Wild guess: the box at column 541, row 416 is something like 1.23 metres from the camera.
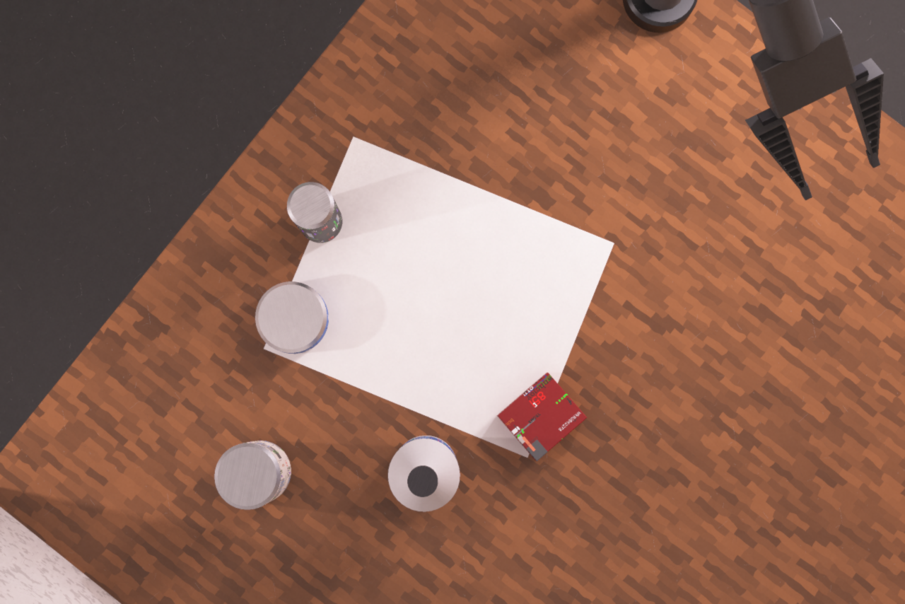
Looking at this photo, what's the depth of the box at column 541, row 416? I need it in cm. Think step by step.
Actual size ≈ 7.9 cm
Endpoints: (516, 438), (567, 394)
Size in pixels = √((567 − 516)² + (438 − 394)²) = 67 px
Focal length ≈ 1310 px
Depth = focal length × actual size / size in pixels = 1310 × 7.9 / 67 = 154.5 cm
